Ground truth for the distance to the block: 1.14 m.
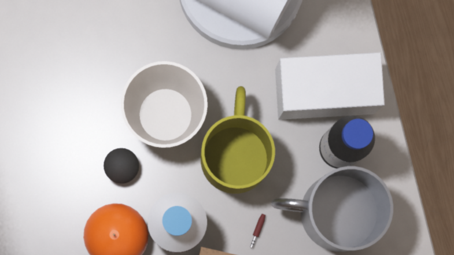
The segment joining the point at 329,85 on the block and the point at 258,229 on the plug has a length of 0.16 m.
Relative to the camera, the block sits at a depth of 1.14 m.
